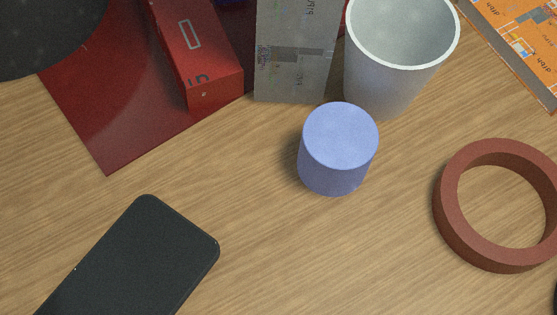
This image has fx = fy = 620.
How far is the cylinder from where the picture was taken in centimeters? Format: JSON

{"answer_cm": 43.6}

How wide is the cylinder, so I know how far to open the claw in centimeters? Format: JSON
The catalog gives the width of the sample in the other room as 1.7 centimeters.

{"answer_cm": 5.2}

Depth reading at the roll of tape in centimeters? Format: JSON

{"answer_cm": 44.3}

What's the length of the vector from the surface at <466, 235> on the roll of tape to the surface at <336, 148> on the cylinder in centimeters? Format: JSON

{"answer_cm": 11.2}

